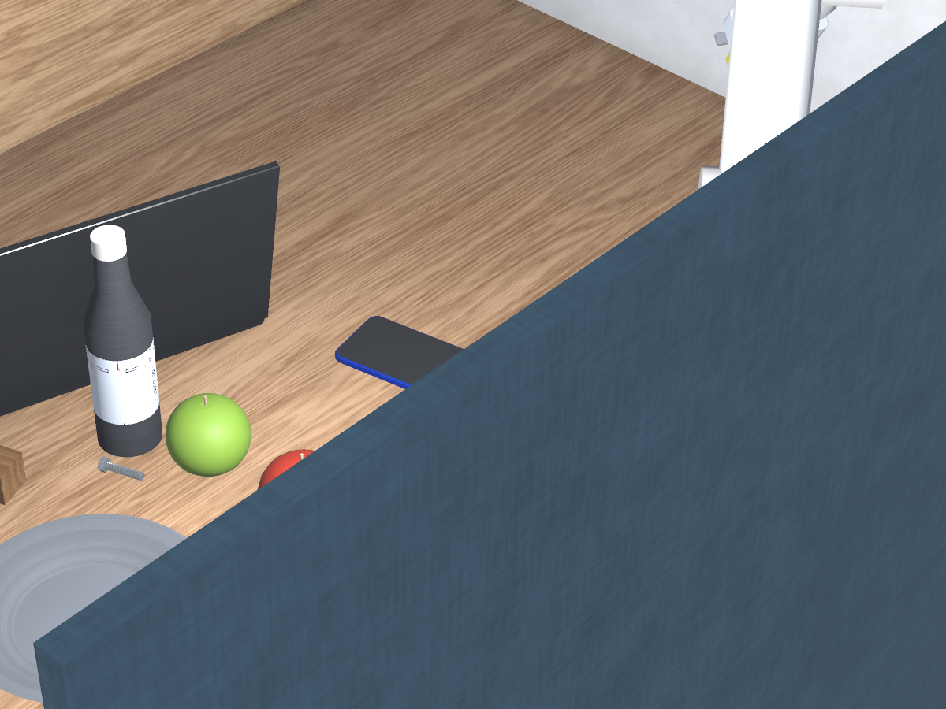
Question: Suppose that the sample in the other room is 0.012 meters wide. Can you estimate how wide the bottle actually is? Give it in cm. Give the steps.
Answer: Distance from the camera ≈ 184.6 cm
Edges: (86, 344), (152, 337)
Size in the image = √((152 − 86)² + (344 − 337)²) = 66 px
Focal length ≈ 2080 px
Actual size = distance from the camera × size in the image ÷ focal length = 184.6 × 66 ÷ 2080 = 5.9 cm
